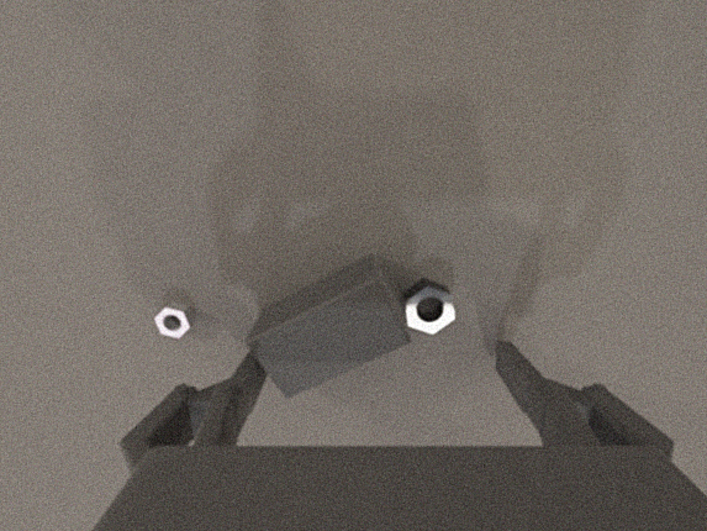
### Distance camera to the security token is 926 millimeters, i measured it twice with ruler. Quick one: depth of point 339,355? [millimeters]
138 mm

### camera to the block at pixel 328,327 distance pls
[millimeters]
134 mm

